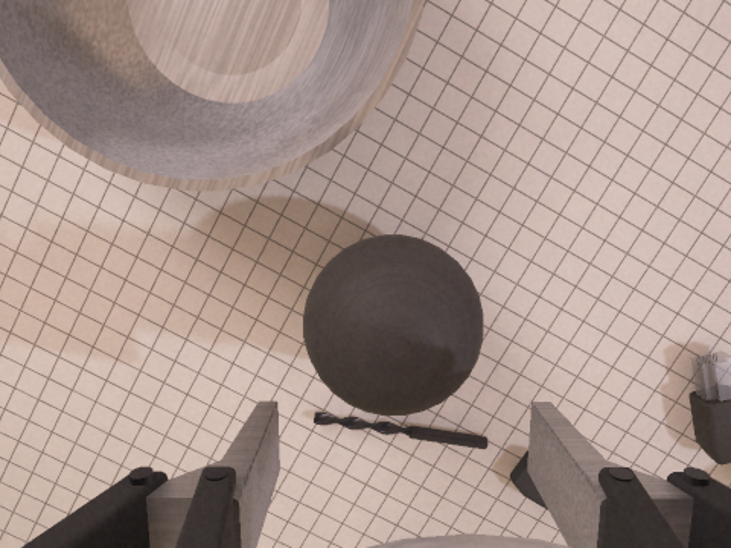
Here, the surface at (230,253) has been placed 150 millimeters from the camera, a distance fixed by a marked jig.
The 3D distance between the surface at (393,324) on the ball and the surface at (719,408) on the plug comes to 104 millimeters.
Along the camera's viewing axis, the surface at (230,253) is 150 millimeters out.
